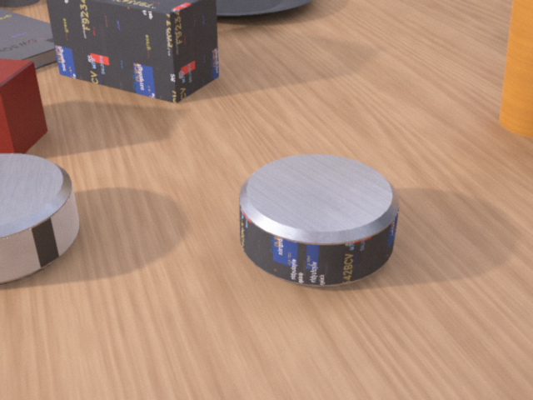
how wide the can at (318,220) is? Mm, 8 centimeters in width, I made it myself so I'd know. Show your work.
Real span = 8.0 cm (given)
There's nothing to calculate: the width is 8.0 cm.
